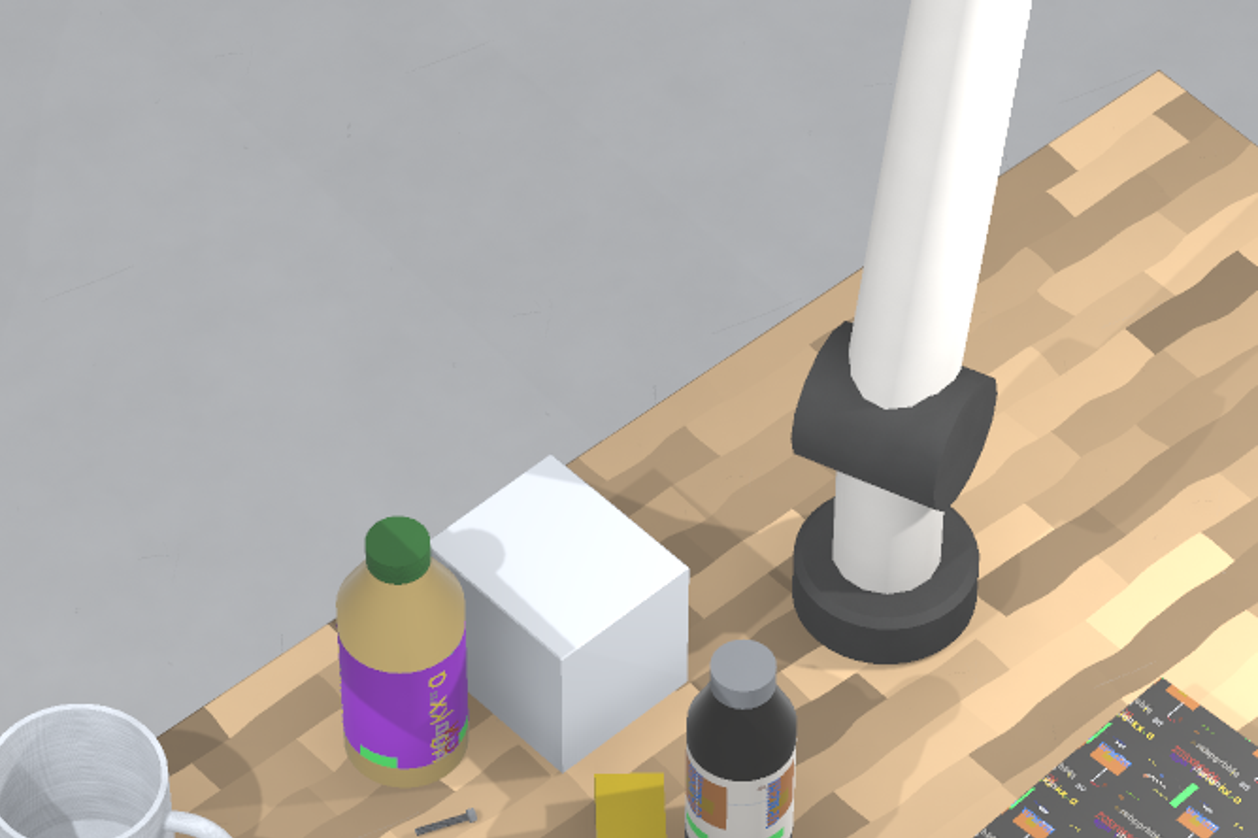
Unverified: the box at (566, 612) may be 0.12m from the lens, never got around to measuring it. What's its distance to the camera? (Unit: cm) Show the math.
Actual size ≈ 11.4 cm
Edges: (469, 676), (654, 539)
Size in pixels = √((654 - 469)² + (676 - 539)²) = 230 px
Focal length ≈ 6020 px
Depth = focal length · actual size / size in pixels = 6020 · 11.4 / 230 = 298.4 cm
